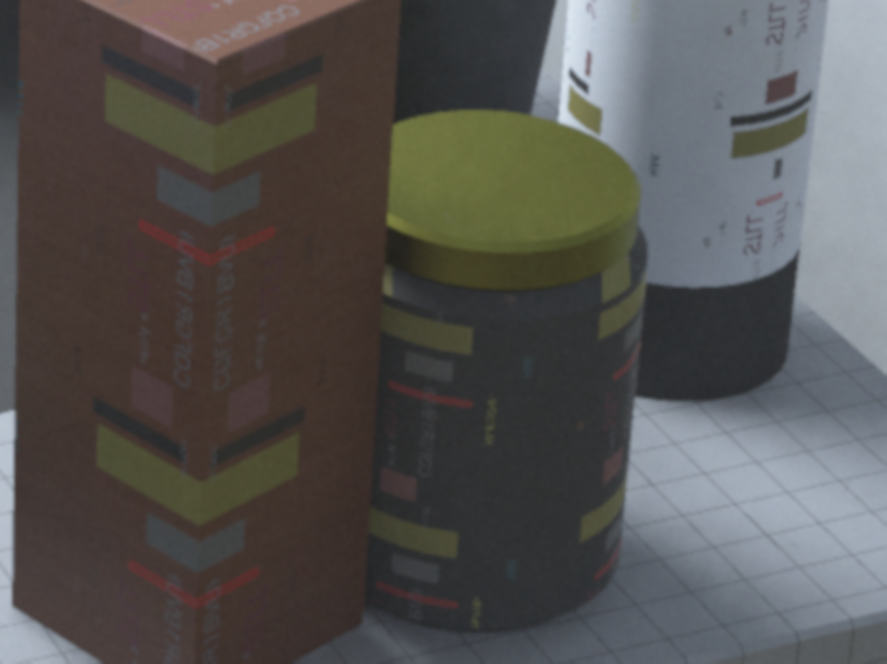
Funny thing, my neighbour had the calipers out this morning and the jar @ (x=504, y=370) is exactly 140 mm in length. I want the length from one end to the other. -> 140 mm.
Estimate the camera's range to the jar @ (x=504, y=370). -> 1042 mm.
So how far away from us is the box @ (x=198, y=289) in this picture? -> 992 mm.
